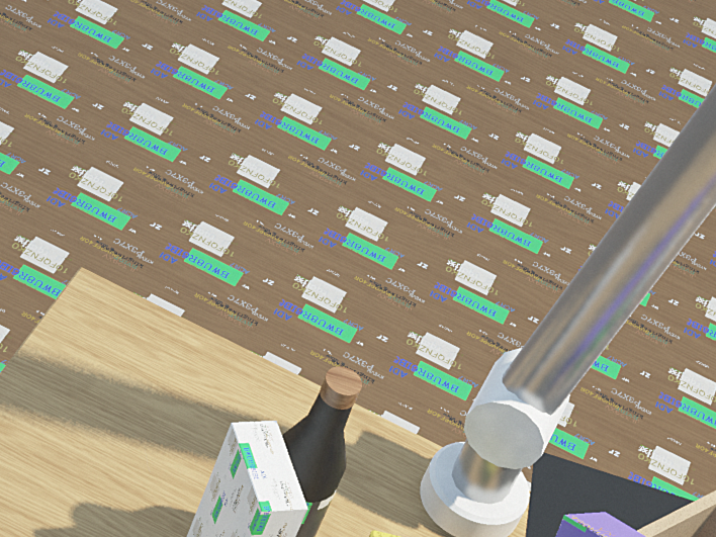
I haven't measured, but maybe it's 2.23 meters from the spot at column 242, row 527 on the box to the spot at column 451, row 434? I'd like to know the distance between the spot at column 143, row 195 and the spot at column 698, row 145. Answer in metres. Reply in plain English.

Around 1.95 meters, point to point.

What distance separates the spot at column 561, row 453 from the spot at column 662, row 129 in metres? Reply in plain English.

Estimated: 0.9 meters.

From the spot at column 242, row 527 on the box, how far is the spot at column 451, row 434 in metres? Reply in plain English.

Around 1.64 meters.

